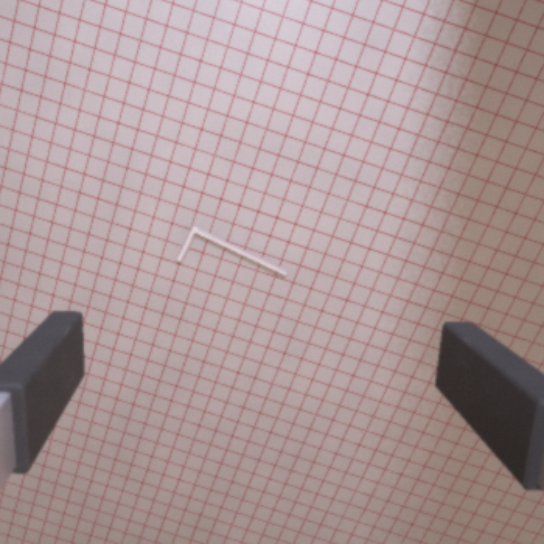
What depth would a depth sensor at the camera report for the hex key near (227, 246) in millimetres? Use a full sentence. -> In camera coordinates, the hex key near (227, 246) has a depth of 323 mm.
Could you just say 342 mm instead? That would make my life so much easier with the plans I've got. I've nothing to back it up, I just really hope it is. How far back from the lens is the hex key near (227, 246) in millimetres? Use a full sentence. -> The z-distance from the camera to the hex key near (227, 246) is 323 mm.
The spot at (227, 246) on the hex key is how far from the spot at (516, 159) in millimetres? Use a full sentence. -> The distance from the spot at (227, 246) on the hex key to the spot at (516, 159) is 221 mm.
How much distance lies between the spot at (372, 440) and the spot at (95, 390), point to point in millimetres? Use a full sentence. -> From the spot at (372, 440) to the spot at (95, 390) it is 244 mm.
